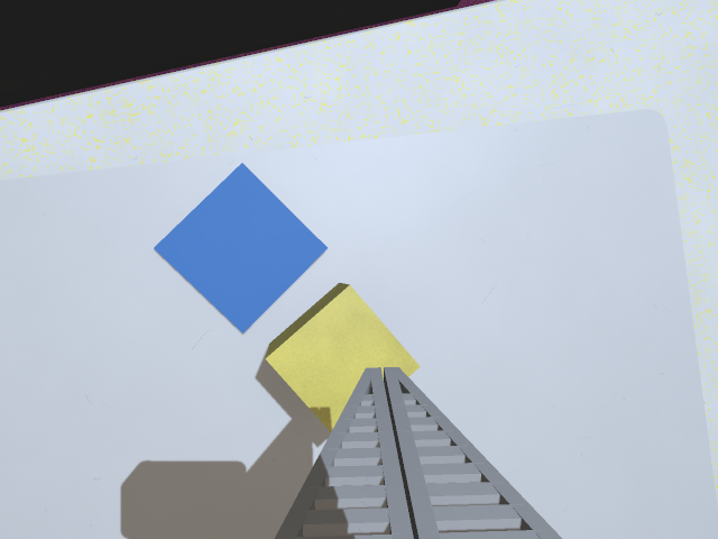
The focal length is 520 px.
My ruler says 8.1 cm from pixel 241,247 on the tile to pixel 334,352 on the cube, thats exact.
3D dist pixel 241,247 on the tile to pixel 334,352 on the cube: 8.1 cm.
